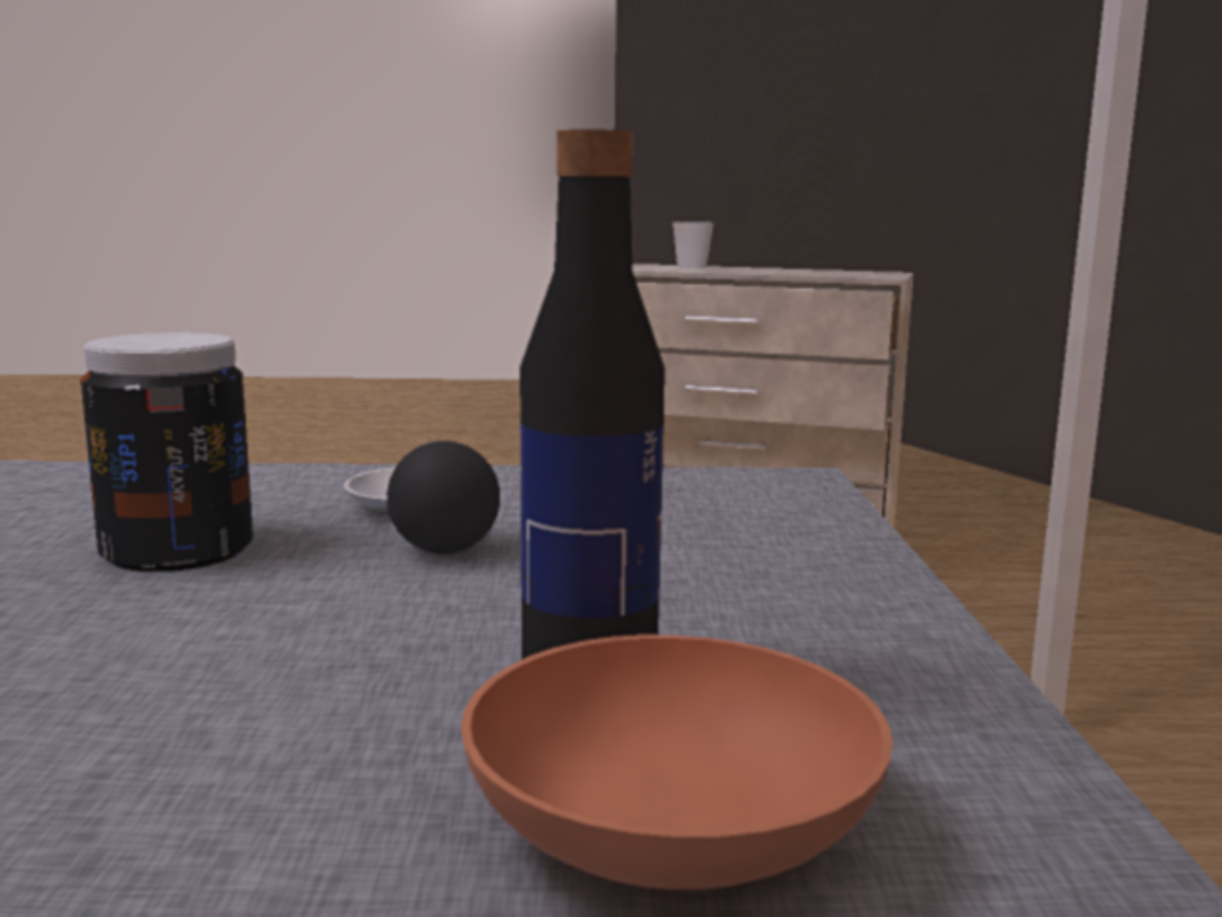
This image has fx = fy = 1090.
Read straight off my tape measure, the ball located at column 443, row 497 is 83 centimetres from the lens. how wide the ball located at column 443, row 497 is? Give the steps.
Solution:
Distance = 83.0 cm (your figure)
Edge pixels: (386, 497), (499, 497)
Apparent span = 499 - 386 = 113 px
Real span = distance * apparent span / focal length = 83.0 * 113 / 1090 = 8.6 cm
